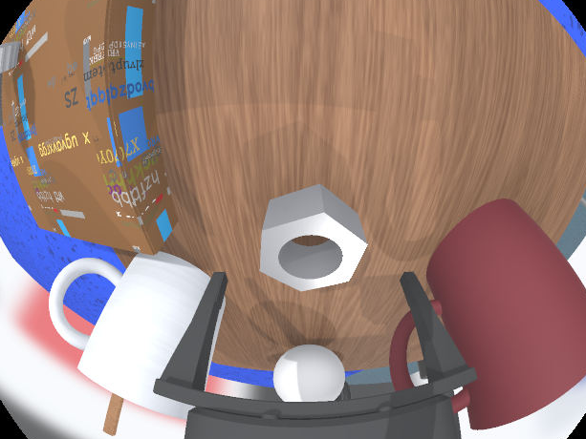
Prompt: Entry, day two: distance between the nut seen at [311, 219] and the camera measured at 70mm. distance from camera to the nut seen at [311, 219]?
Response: 70mm

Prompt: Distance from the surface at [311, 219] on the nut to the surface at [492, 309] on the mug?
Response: 87mm

